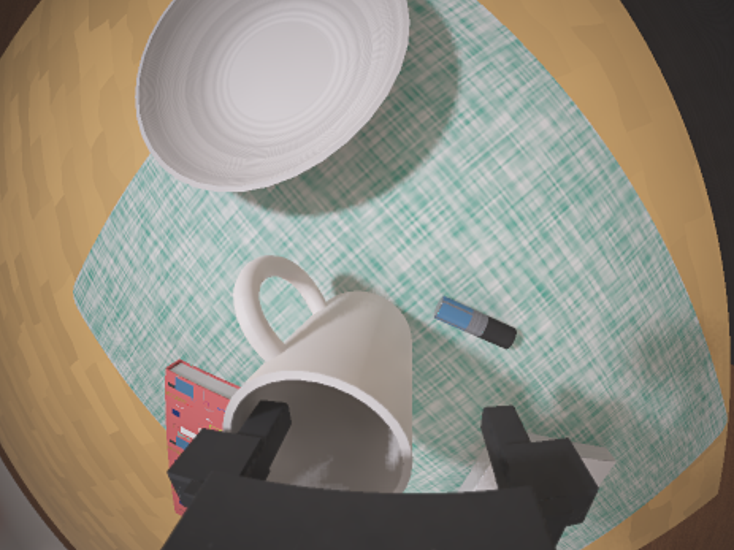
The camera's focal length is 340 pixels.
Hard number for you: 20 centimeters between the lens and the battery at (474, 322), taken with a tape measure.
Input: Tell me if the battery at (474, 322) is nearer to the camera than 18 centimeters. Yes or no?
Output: no
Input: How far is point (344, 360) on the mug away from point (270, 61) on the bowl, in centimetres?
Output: 20
